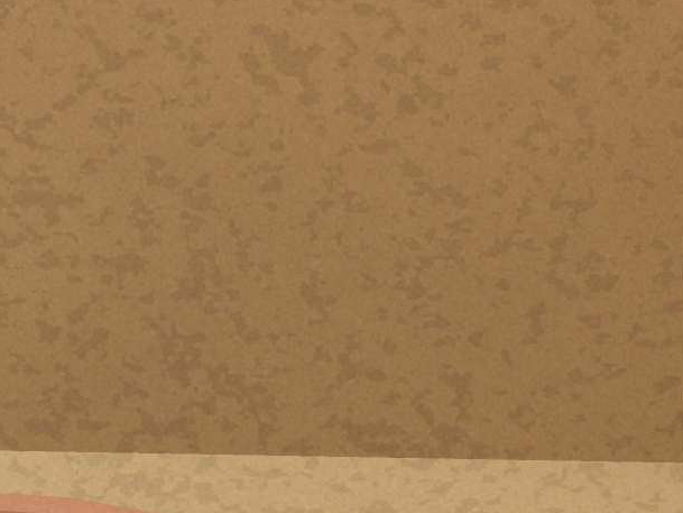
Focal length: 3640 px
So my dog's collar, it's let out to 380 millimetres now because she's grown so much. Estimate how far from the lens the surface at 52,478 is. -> Maybe 499 millimetres.
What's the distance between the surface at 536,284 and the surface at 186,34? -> ~59 millimetres
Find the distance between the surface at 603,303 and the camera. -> About 478 millimetres.
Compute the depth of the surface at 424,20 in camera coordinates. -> Approximately 451 millimetres.
